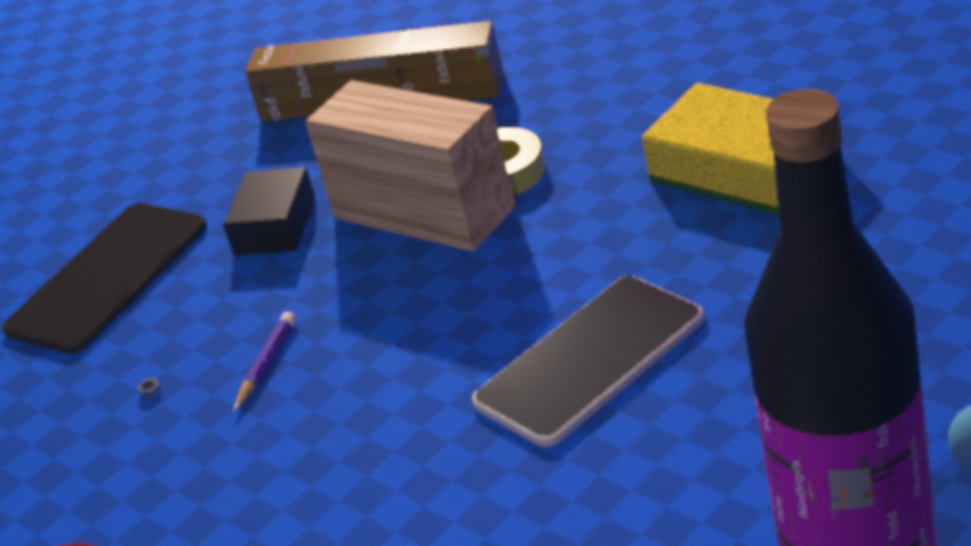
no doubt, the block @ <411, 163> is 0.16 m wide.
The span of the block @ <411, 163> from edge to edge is 0.16 m.
